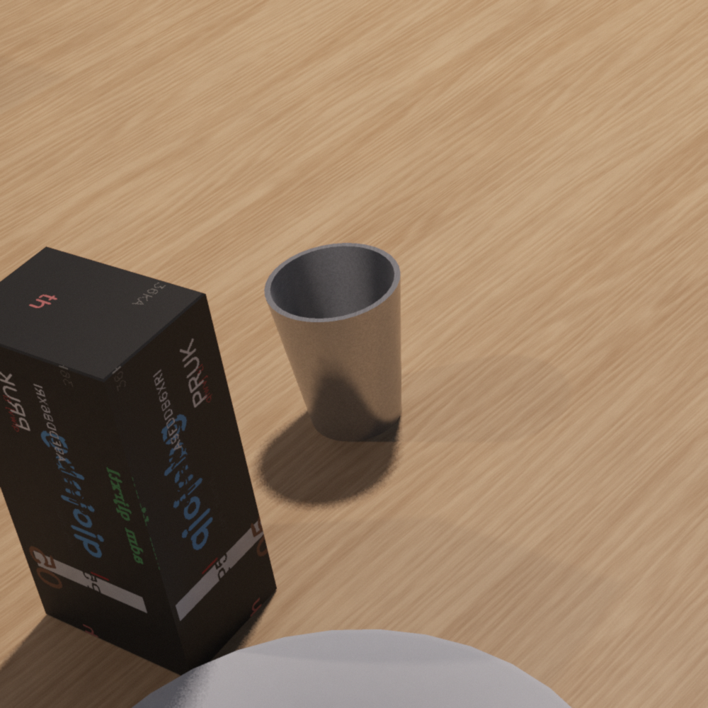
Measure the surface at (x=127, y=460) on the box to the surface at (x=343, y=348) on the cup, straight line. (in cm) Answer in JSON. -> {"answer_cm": 17.9}
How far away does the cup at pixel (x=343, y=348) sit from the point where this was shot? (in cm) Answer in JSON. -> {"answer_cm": 82.7}
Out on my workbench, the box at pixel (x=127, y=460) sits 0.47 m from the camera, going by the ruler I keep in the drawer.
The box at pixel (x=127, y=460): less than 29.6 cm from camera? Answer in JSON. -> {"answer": false}
